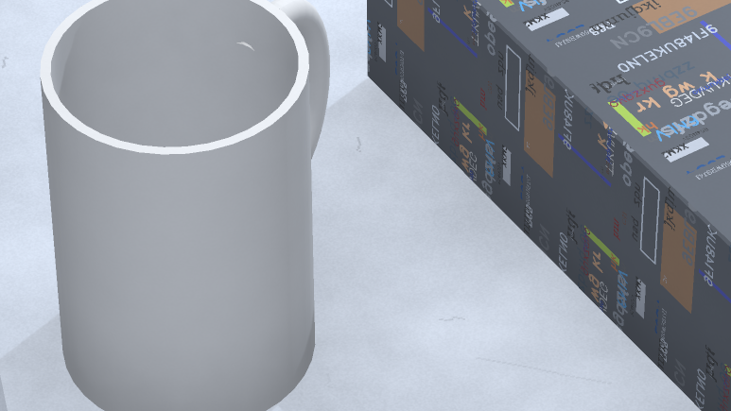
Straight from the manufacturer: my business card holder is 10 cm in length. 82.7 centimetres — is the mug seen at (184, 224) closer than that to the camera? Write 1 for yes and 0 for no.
0

